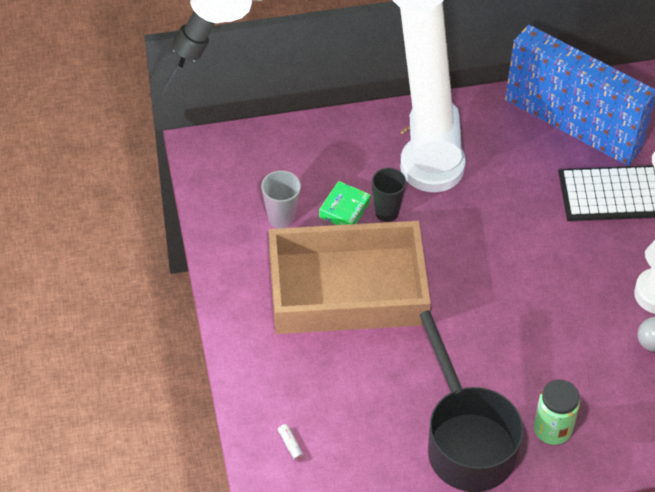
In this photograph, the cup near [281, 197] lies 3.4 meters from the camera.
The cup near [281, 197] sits 3.4 meters from the camera.
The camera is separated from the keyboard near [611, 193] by 3.44 meters.
